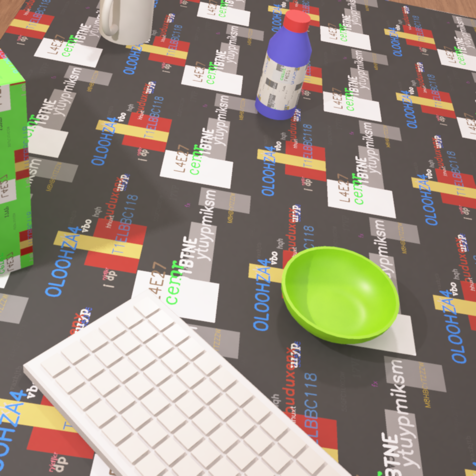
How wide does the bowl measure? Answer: roughly 10.9 centimeters
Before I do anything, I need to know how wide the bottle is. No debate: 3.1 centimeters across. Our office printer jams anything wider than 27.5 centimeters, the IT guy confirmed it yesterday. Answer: From what you told me, 3.1 centimeters.
